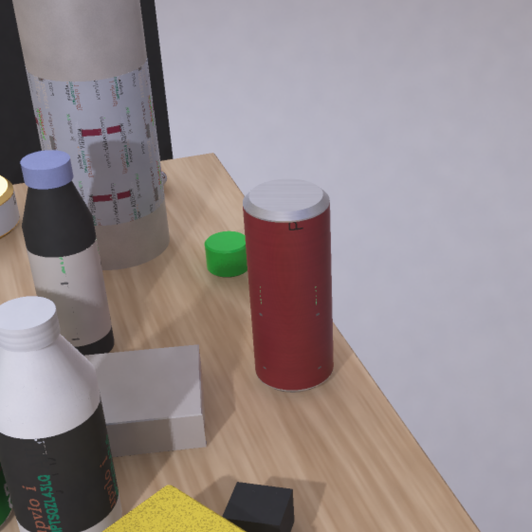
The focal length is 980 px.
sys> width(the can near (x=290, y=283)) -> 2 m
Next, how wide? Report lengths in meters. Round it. Roughly 0.05 m. The 2 m figure must have the wrong number or unit.
